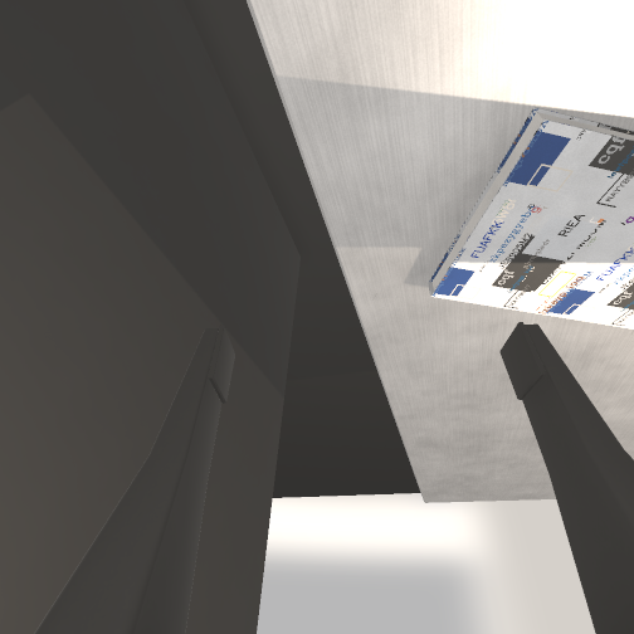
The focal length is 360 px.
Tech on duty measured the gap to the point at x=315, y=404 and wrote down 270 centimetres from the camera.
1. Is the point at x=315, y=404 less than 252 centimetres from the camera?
No.
